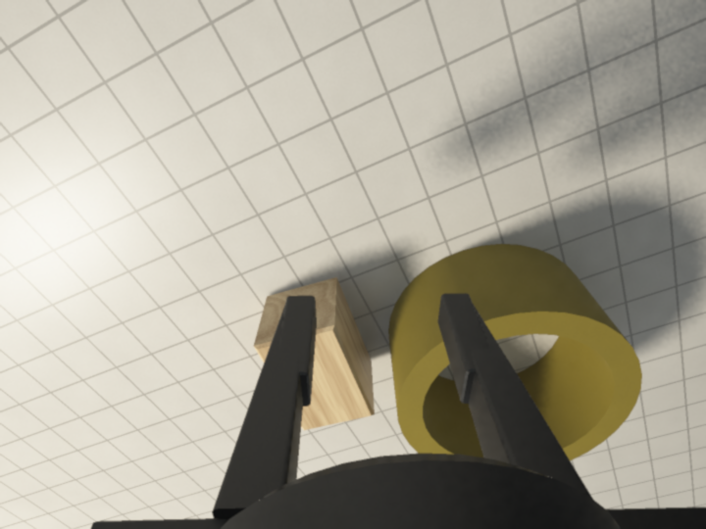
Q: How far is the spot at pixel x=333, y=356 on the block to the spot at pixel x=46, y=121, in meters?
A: Straight line: 0.141 meters.
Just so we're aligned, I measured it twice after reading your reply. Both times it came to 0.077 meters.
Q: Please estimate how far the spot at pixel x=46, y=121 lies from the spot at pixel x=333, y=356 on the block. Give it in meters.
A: I get 0.077 meters.
